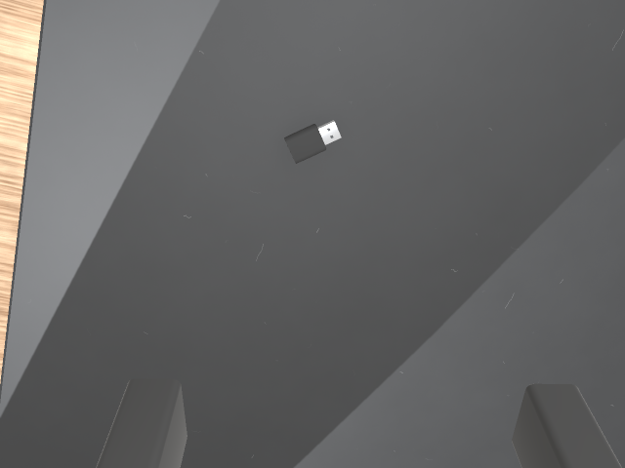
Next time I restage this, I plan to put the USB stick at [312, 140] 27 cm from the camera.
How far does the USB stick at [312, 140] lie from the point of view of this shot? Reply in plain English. Roughly 37.7 cm.
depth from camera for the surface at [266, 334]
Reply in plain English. Roughly 43.3 cm.
